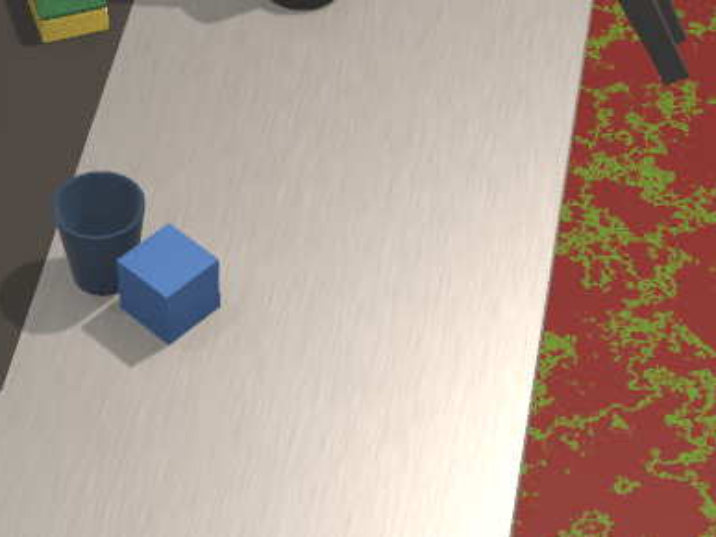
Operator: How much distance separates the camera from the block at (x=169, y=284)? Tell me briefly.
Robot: Looks like 1.79 meters.
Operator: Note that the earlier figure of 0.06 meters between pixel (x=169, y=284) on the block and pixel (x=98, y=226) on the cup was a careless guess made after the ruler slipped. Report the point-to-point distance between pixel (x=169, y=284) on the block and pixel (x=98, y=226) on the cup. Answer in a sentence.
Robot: I get 0.11 meters.
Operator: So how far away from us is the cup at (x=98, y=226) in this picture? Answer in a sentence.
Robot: The depth is 1.87 meters.
